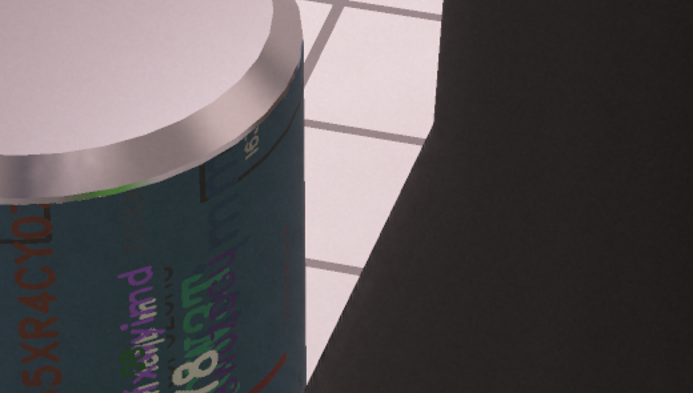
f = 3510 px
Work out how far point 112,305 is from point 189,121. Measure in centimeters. 2.7 cm
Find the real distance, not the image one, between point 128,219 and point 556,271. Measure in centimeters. 13.5 cm
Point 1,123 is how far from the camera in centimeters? 46.1 cm
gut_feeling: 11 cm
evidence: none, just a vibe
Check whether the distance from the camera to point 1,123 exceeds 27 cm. yes
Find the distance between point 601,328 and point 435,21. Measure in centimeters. 34.1 cm
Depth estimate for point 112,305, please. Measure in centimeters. 46.8 cm
